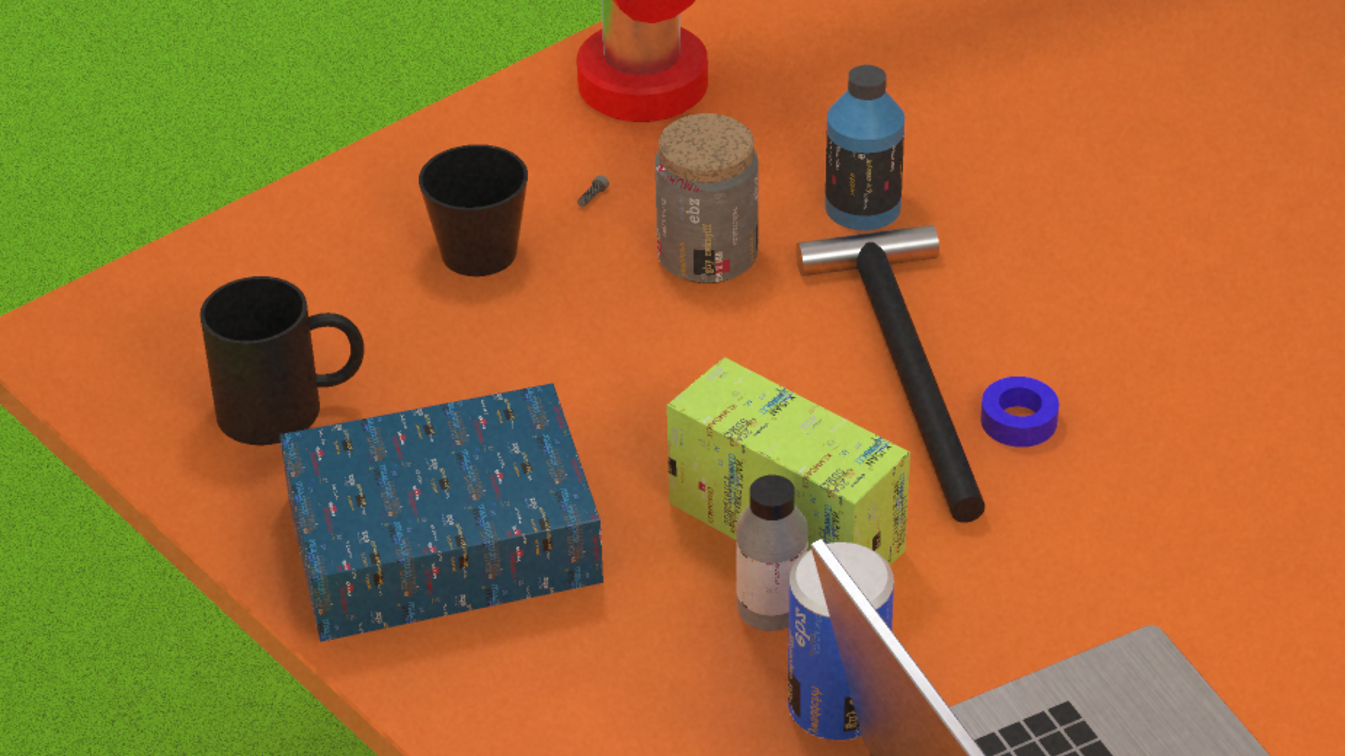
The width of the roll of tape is 0.06 m.
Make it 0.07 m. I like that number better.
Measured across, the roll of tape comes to 0.06 m.
